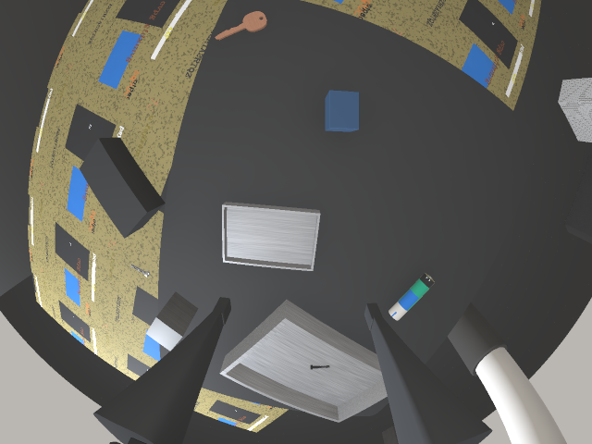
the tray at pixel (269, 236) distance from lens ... 246 mm
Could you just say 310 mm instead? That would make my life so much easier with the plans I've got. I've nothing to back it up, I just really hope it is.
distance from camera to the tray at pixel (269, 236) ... 246 mm
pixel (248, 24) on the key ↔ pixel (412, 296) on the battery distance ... 341 mm
